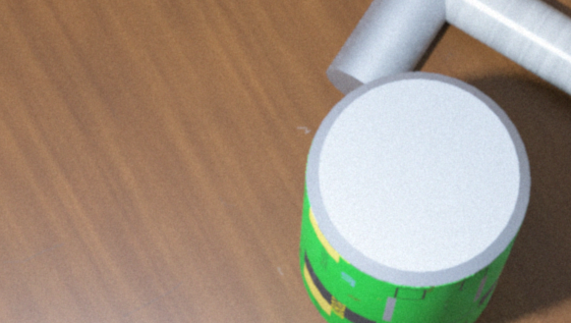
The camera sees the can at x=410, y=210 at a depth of 79.3 cm.
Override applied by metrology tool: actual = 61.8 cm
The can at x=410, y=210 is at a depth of 61.8 cm.
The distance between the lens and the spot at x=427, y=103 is 62.6 cm.
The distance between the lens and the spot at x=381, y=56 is 69.9 cm.
